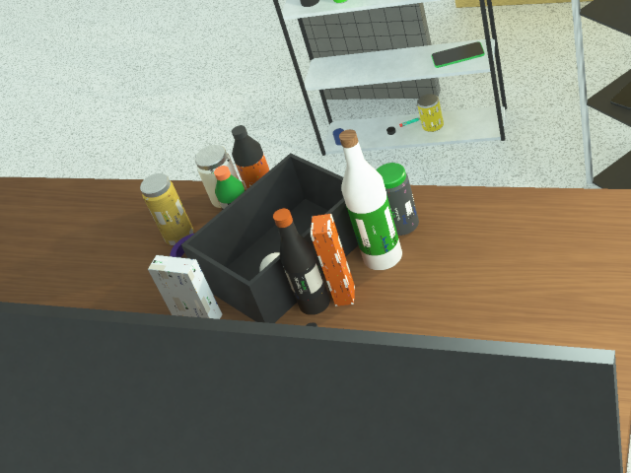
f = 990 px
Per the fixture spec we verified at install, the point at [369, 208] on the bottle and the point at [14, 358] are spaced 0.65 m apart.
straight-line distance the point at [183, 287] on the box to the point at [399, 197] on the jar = 0.43 m.
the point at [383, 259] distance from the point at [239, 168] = 0.38 m.
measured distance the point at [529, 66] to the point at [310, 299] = 1.97 m.
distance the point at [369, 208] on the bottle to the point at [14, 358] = 0.65 m.
